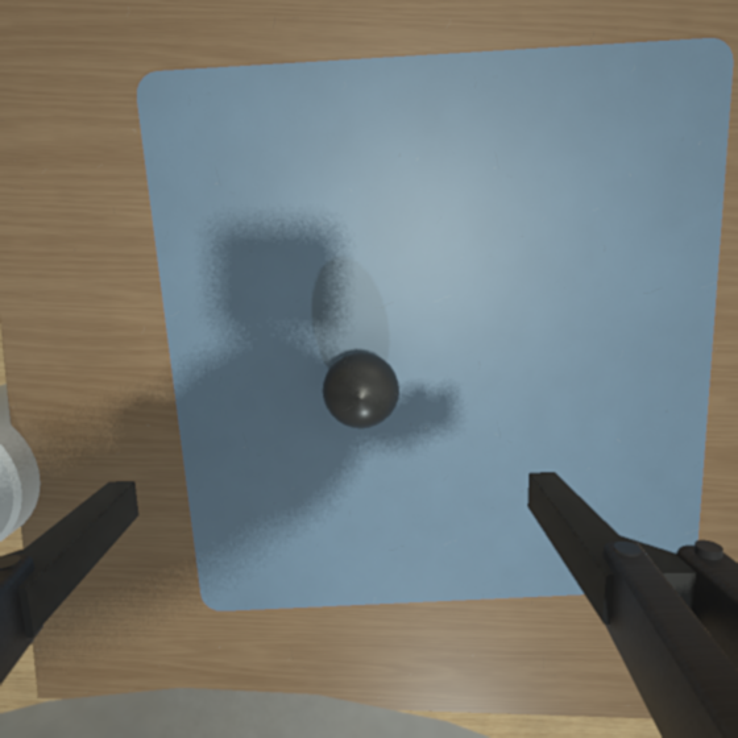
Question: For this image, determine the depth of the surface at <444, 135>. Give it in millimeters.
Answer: 298 mm

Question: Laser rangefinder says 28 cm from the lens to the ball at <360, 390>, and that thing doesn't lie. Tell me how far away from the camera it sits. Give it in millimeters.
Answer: 280 mm

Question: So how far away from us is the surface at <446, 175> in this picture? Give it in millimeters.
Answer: 299 mm

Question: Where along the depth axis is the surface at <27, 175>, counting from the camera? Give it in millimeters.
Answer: 300 mm

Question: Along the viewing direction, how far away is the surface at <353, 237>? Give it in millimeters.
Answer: 305 mm

